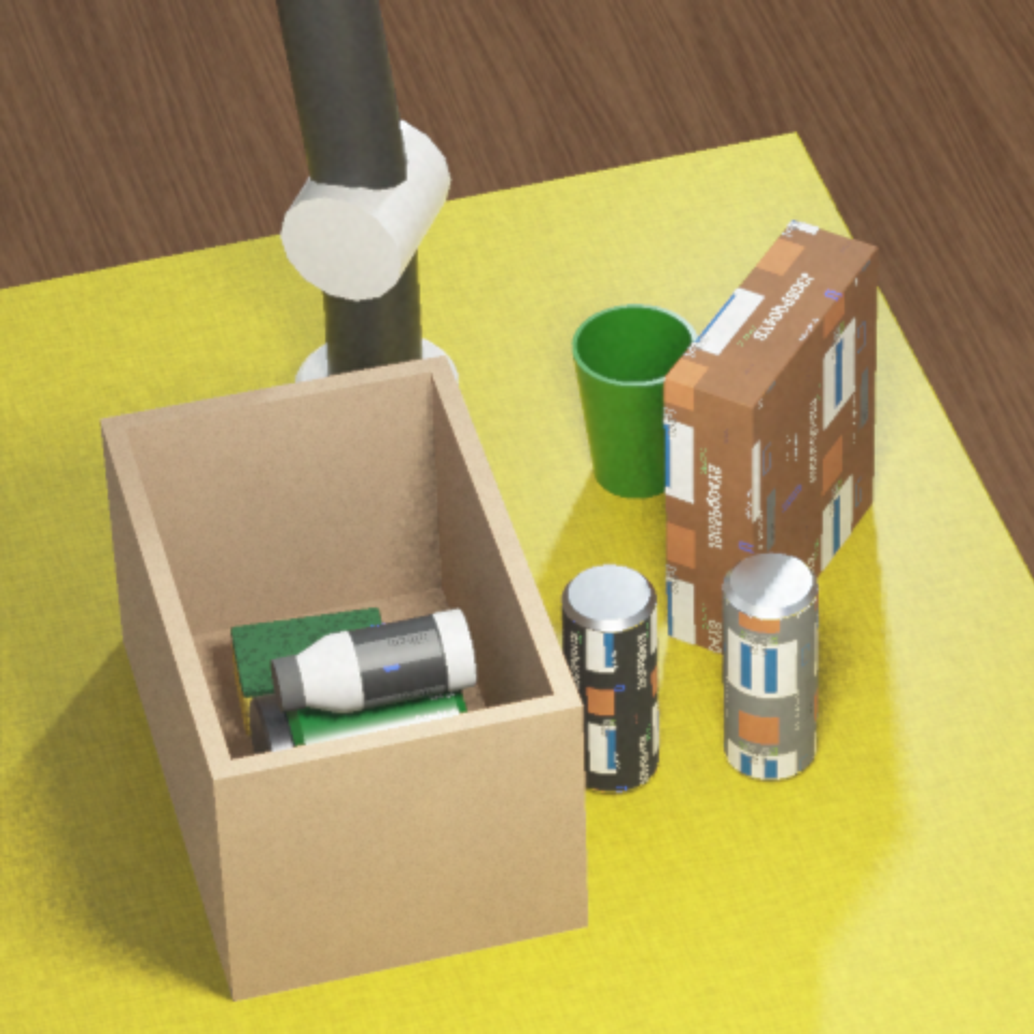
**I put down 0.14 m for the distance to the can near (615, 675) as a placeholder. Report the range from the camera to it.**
about 3.09 m

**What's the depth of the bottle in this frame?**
about 3.05 m

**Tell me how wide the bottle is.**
about 0.04 m

